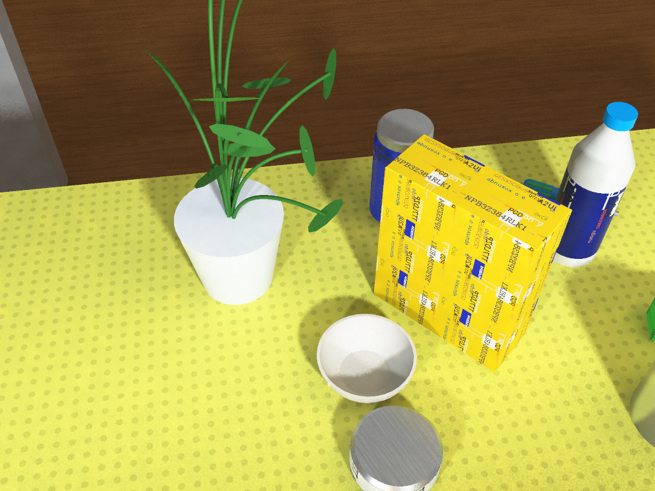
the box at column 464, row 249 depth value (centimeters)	65.6
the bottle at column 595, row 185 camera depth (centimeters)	73.9
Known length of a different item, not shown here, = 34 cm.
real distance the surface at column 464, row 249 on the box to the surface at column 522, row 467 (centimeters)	21.5
